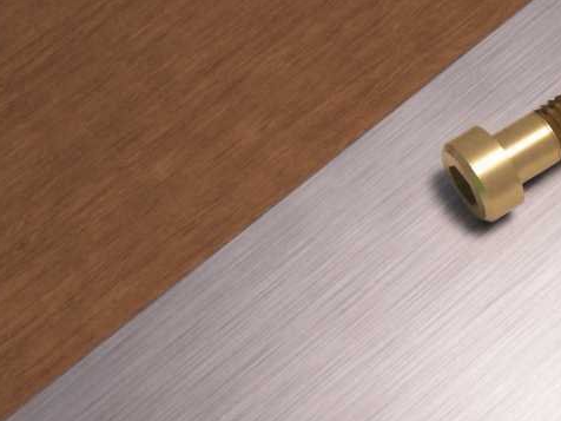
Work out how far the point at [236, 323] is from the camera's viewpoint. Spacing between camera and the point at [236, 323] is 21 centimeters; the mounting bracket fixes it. 21 centimeters
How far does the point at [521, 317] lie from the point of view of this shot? 19 centimeters
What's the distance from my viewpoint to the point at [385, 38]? 115 centimeters
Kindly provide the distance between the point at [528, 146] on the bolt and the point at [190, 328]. 11 centimeters
